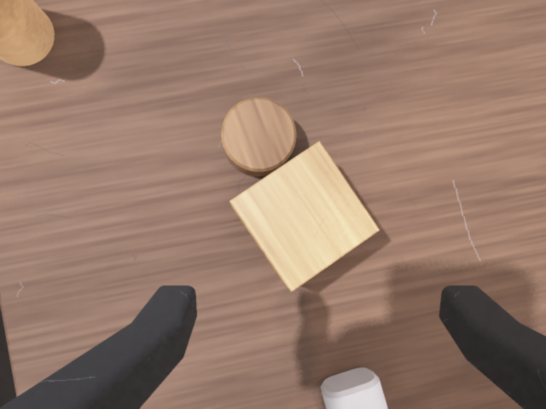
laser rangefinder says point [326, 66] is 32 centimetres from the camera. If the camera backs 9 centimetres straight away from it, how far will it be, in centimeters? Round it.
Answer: 41
